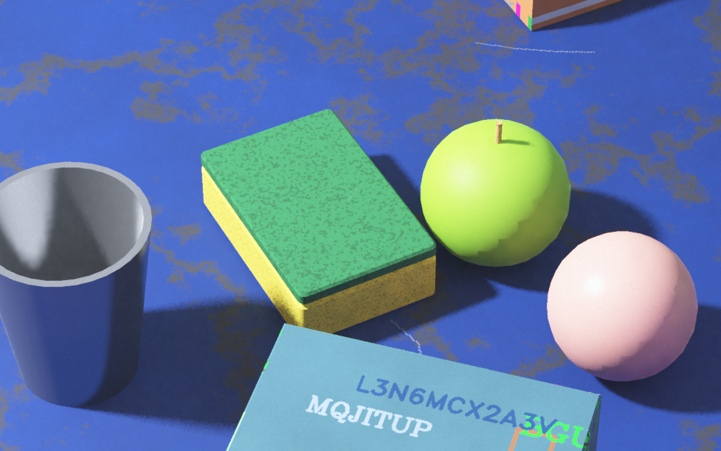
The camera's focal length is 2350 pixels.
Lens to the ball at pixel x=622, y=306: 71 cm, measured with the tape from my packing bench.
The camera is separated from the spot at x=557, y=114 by 83.3 cm.
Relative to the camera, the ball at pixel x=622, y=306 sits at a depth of 71 cm.
